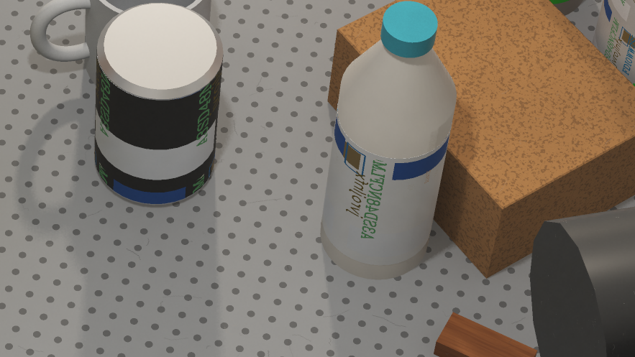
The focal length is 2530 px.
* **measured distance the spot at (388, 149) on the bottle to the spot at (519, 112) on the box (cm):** 13
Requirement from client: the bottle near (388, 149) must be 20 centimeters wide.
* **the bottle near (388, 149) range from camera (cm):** 141
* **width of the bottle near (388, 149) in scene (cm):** 6
